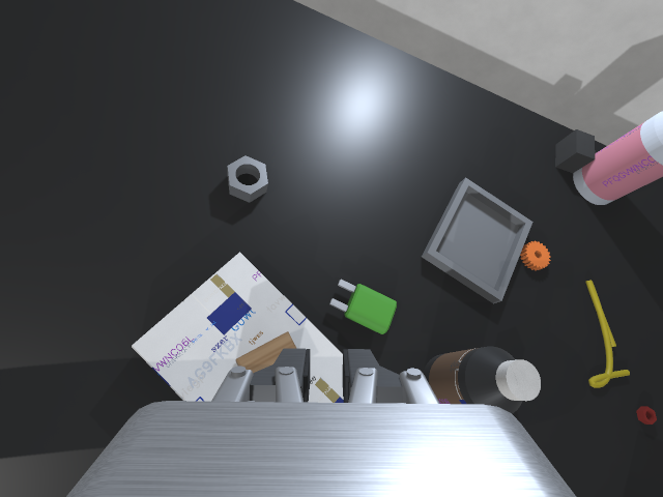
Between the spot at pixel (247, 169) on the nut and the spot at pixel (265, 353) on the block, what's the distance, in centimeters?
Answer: Around 20 cm.
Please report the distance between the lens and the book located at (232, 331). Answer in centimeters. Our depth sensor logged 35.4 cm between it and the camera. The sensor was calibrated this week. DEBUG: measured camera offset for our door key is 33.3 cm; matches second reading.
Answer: It's 35.4 cm.
